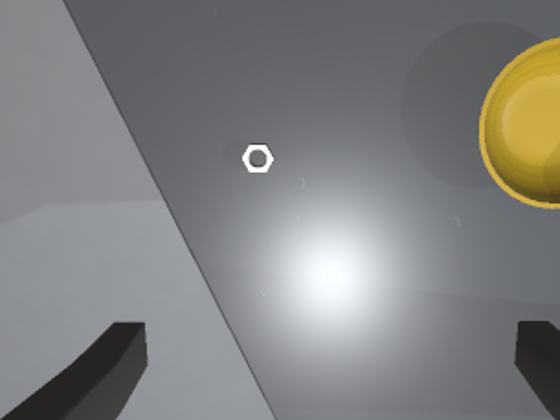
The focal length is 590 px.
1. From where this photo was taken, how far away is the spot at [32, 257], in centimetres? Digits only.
121.3
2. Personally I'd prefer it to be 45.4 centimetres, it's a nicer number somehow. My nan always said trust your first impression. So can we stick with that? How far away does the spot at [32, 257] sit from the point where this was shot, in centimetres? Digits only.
121.3
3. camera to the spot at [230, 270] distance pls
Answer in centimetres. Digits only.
37.2
